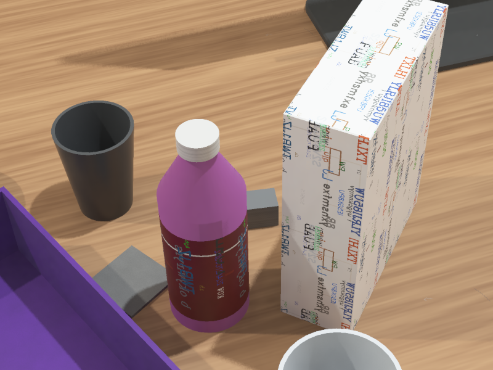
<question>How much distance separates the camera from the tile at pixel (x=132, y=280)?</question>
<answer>765 mm.</answer>
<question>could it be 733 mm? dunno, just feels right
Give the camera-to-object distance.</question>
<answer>Looks like 765 mm.</answer>
